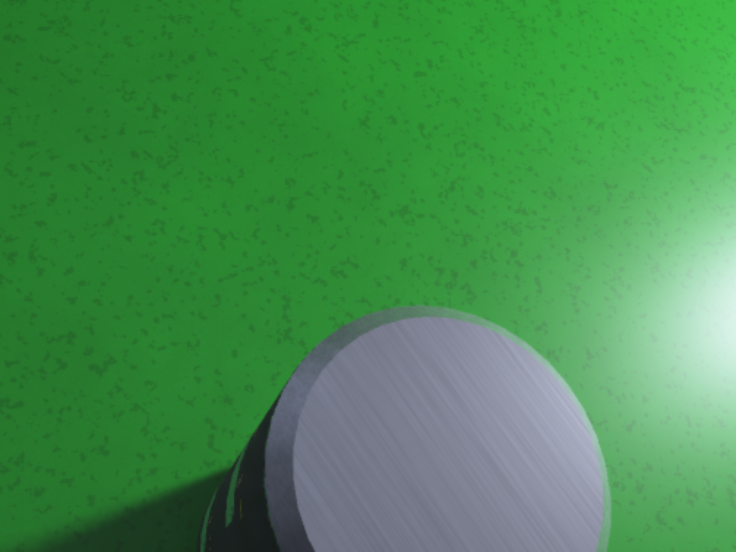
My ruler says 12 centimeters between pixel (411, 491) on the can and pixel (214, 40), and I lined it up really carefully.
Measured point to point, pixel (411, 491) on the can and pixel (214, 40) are 12 centimeters apart.
